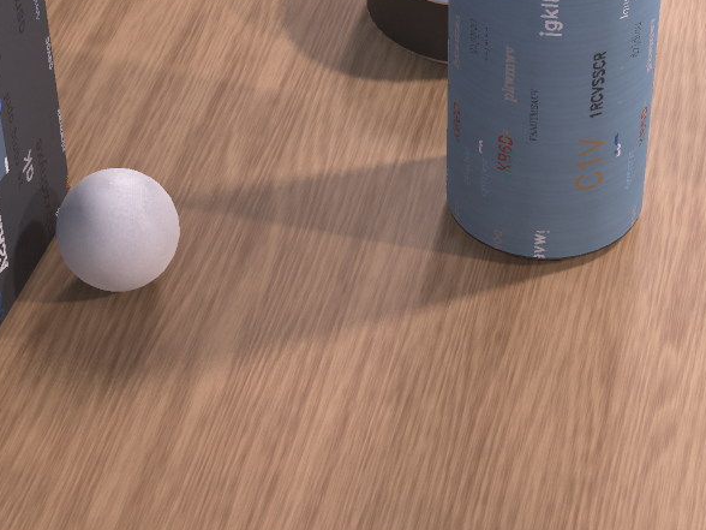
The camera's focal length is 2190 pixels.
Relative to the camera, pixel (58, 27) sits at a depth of 824 millimetres.
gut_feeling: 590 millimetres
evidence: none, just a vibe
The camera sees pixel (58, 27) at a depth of 824 millimetres.
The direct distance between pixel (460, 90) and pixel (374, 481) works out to 129 millimetres.
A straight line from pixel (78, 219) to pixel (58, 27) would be 156 millimetres long.
